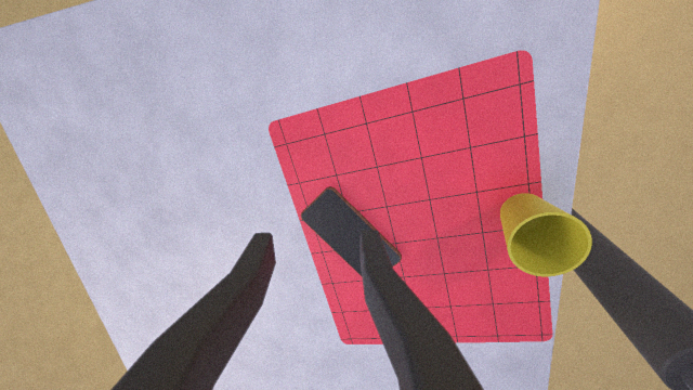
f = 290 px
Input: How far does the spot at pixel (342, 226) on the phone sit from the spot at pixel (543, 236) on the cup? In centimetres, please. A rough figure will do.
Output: 25 cm
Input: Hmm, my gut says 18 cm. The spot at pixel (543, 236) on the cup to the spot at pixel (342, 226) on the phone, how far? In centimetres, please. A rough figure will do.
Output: 25 cm
